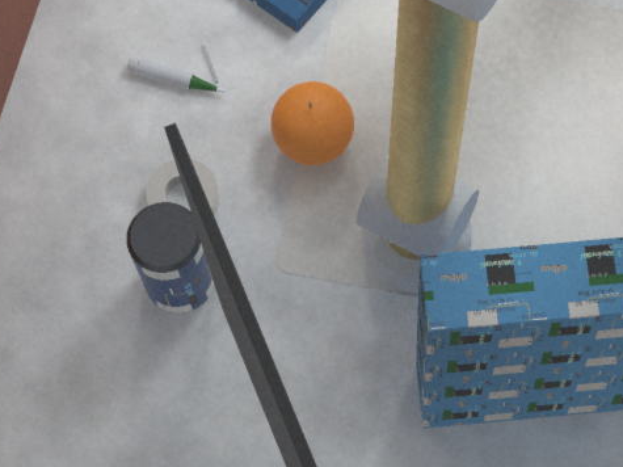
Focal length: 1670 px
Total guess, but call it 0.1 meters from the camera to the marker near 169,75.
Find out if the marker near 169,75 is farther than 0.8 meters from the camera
Yes.
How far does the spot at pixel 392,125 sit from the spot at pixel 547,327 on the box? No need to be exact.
0.2 meters.
